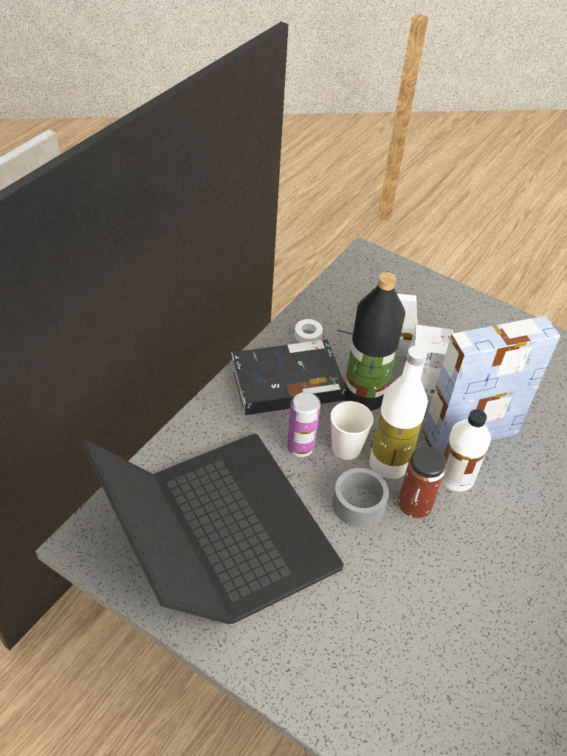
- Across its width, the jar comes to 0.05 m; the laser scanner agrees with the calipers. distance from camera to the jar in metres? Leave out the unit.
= 1.15
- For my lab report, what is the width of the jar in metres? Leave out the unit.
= 0.05
